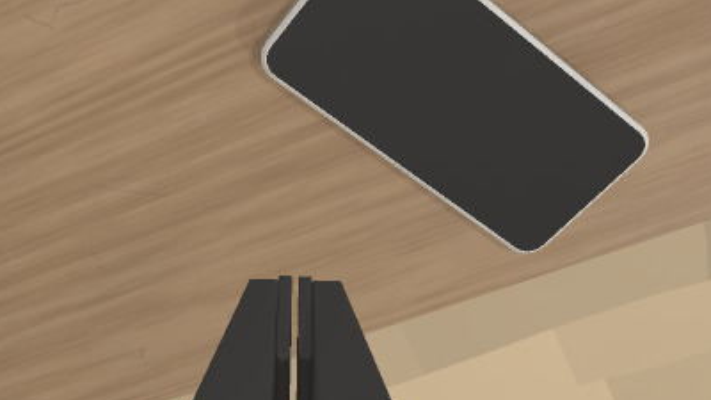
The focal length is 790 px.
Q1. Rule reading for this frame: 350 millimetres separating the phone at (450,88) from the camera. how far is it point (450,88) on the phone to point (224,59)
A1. Roughly 100 millimetres.

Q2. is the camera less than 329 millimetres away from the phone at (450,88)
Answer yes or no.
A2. No.

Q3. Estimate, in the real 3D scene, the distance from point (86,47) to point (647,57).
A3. Roughly 247 millimetres.

